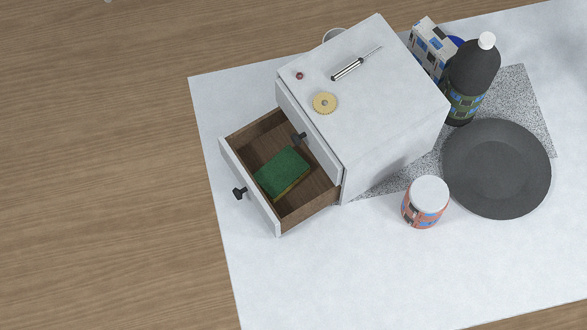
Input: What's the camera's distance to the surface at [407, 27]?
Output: about 8.8 feet
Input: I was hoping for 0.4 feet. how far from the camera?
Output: about 8.8 feet
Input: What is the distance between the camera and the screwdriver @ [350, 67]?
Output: about 5 feet
